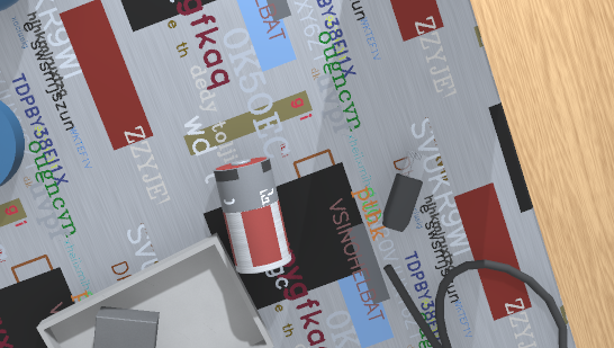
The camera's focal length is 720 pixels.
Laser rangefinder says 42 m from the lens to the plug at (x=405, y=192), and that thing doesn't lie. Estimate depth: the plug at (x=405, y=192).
42 m can't be right. It looks like about 42.4 centimetres.
